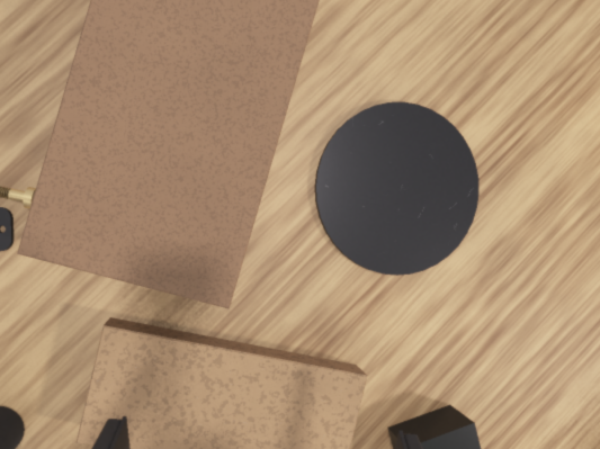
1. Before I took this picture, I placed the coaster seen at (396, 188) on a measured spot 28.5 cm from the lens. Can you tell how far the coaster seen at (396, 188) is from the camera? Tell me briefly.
28.5 cm.
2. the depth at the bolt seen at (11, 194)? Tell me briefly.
23.4 cm from the camera.
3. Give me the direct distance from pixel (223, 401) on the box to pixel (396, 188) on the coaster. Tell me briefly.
Straight line: 15.9 cm.
